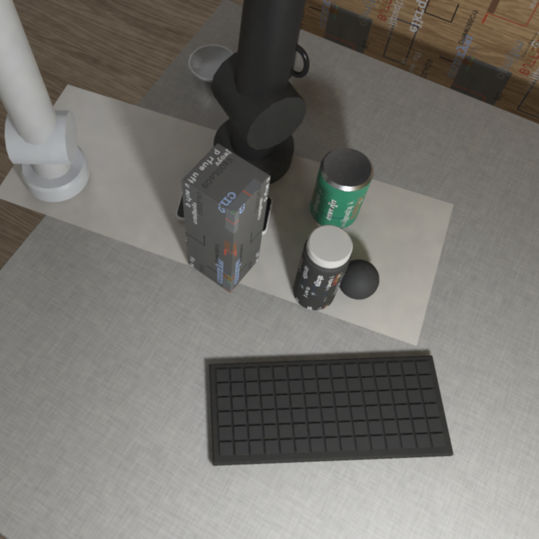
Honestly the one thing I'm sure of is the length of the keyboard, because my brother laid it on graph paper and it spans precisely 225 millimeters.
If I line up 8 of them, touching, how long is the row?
1800 millimeters.
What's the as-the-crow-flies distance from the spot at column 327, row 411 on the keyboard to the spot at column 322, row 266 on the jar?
Approx. 141 millimeters.
